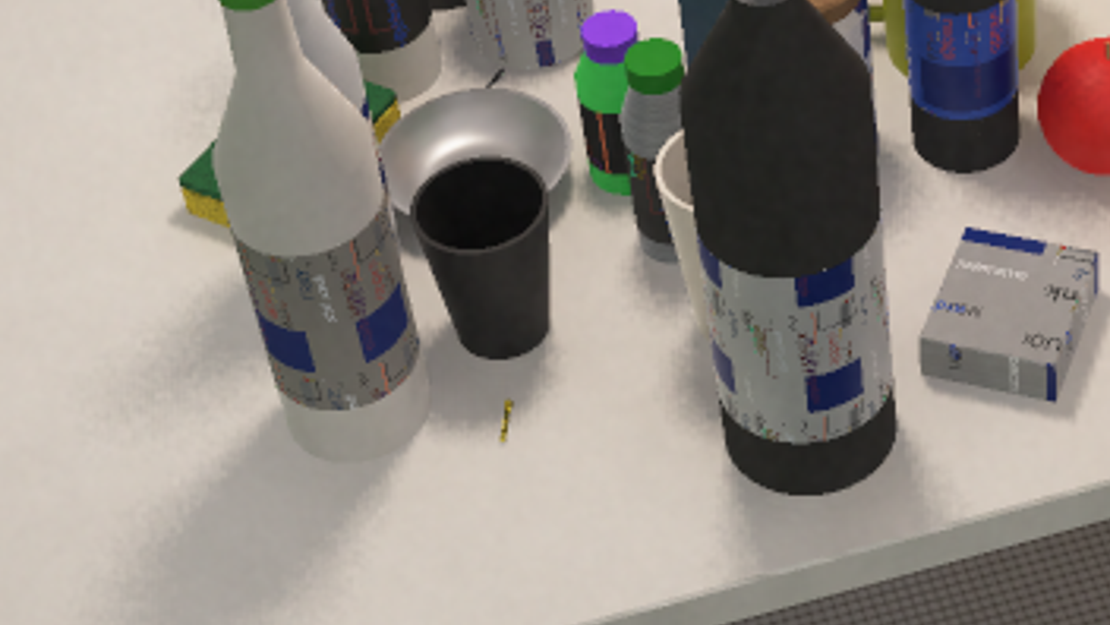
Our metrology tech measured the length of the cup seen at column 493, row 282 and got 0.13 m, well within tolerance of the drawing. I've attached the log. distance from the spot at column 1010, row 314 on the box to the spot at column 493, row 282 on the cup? 0.33 m
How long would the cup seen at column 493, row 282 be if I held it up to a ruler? 0.13 m
